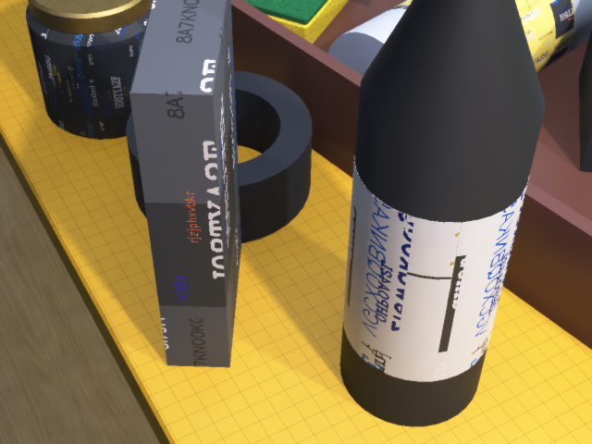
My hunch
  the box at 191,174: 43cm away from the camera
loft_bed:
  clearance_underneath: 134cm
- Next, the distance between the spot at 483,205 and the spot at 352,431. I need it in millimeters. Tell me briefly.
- Just about 164 millimetres.
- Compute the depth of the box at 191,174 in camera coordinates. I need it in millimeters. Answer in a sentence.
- It's about 428 millimetres away.
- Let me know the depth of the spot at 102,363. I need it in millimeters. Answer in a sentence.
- The camera is 1485 millimetres from the spot at 102,363.
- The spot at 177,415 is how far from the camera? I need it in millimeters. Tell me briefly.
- Somewhere near 506 millimetres.
